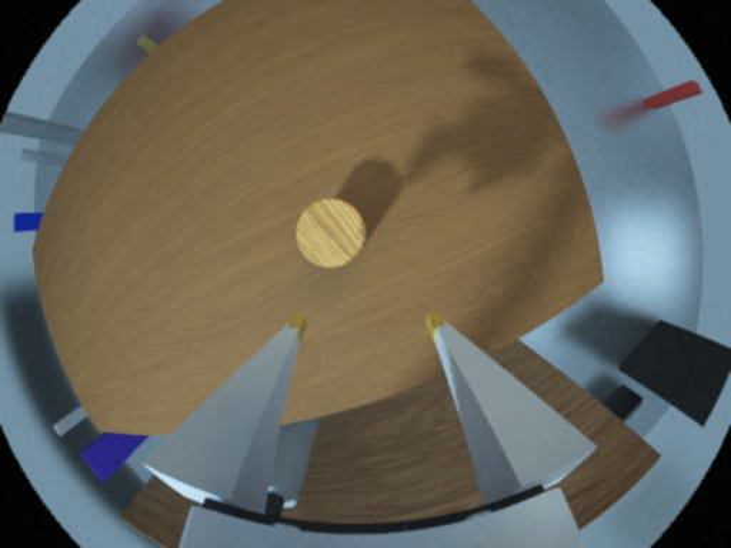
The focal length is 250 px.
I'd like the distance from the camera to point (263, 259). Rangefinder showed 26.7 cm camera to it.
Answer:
You said it's 26.7 cm.
